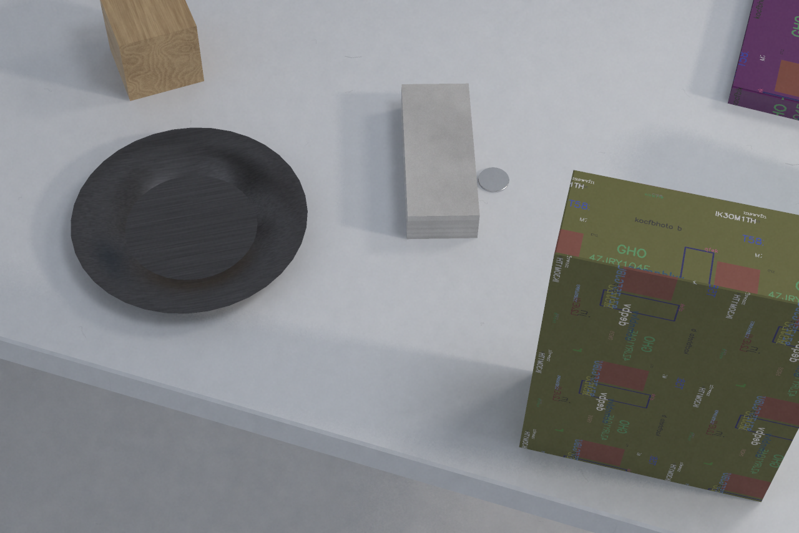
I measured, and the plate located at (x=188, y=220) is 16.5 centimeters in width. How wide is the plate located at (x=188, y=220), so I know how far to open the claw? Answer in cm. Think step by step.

True span = 16.5 cm (as stated)
Answer: 16.5 cm
